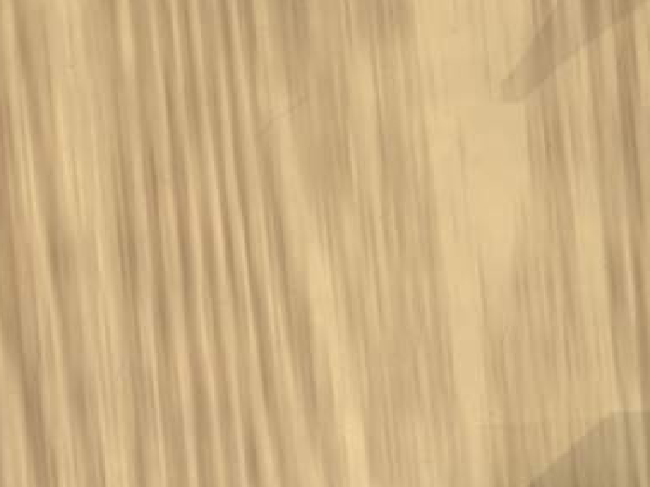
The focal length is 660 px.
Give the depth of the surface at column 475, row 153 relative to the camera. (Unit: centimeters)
30.1 cm
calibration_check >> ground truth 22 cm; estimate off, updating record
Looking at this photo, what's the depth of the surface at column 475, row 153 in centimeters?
22 cm
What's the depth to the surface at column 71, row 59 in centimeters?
20.9 cm
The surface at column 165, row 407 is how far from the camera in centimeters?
20.2 cm
